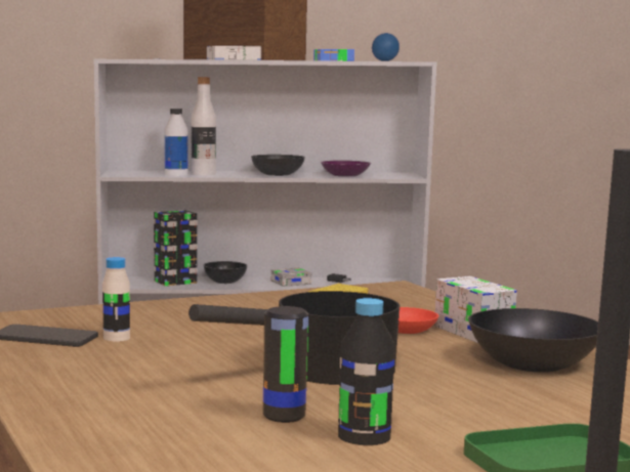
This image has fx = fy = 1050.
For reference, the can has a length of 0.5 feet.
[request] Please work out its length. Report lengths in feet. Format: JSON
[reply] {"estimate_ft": 0.5}
